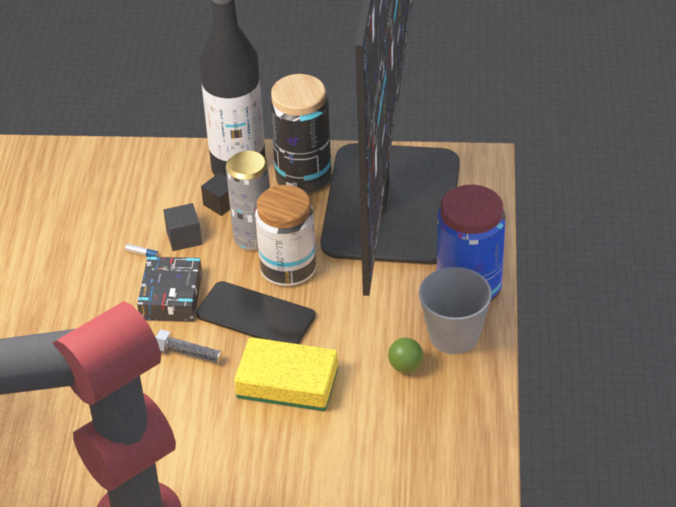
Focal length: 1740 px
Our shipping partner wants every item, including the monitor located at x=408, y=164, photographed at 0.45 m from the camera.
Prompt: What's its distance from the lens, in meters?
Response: About 2.36 m

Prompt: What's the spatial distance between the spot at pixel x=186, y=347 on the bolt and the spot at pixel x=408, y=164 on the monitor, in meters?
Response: About 0.43 m

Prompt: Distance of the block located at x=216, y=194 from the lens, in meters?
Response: About 2.29 m

